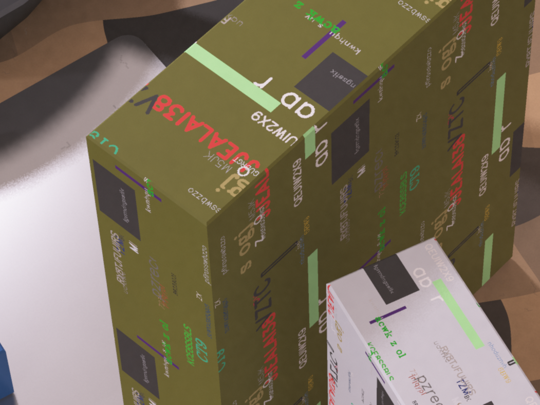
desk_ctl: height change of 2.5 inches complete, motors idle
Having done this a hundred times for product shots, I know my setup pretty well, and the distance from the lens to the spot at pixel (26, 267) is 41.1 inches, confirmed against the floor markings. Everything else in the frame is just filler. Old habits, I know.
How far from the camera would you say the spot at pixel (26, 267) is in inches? The depth is 41.1 inches.
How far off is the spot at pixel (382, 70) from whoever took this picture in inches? Depth: 33.1 inches.
